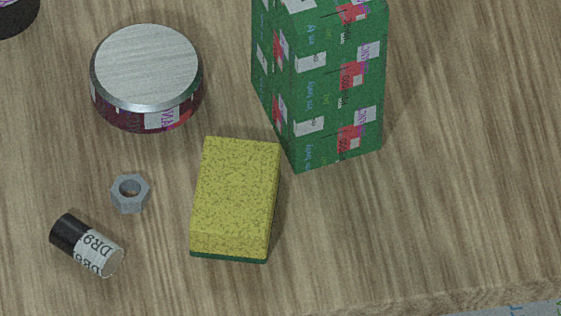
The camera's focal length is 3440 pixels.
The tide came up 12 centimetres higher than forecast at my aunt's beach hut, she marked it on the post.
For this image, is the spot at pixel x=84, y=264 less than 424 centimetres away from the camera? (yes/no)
yes
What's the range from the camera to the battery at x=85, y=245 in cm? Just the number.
247
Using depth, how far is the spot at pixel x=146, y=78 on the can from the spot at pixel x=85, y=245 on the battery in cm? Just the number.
15
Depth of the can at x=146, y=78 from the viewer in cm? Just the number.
255
